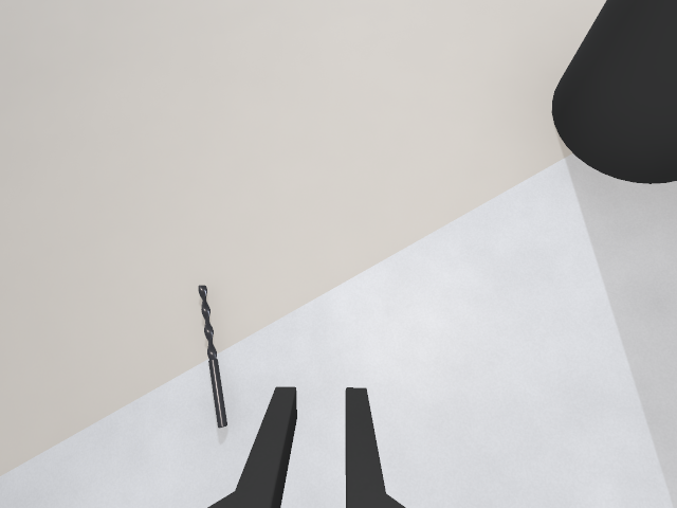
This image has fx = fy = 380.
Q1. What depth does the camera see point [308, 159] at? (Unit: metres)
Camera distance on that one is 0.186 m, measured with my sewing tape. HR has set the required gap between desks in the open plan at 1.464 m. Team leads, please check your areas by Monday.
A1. 0.186 m

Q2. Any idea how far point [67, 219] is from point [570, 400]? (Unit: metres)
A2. 0.238 m

